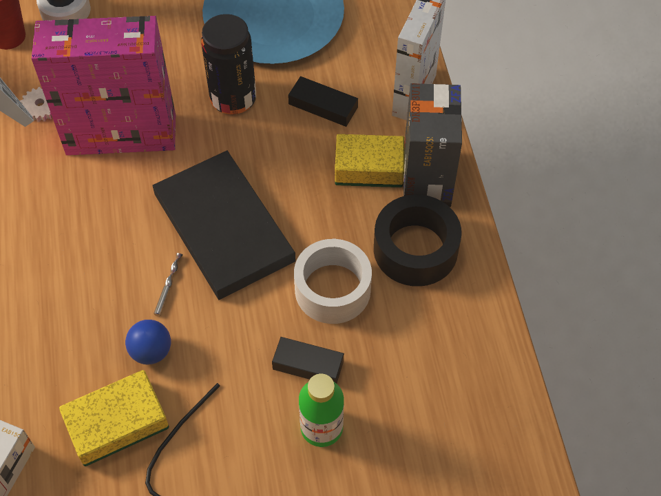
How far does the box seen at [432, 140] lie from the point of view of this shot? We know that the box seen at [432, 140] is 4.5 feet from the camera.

4.5 feet

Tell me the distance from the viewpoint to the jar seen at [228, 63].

4.9 feet

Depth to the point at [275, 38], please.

5.4 feet

